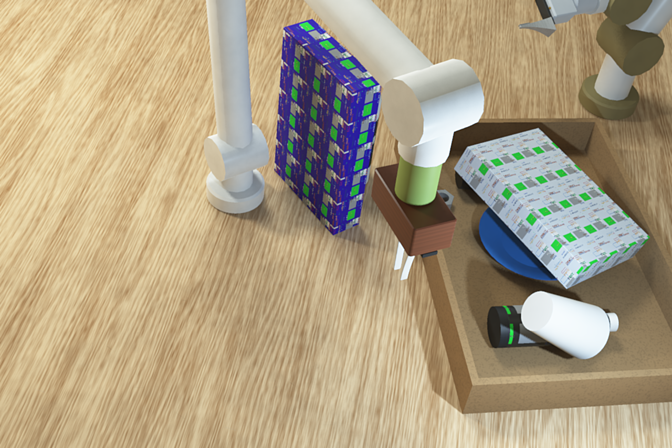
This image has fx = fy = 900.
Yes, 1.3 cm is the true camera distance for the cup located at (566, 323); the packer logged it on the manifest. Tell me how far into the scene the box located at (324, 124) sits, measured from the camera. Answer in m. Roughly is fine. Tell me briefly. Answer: Its depth is about 1.5 m.
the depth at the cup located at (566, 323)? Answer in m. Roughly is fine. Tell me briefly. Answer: I think there's been a mix-up: it looks like 1.3 m, not 1.3 cm.
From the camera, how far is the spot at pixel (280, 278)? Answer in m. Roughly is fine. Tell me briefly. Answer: 1.5 m or so.
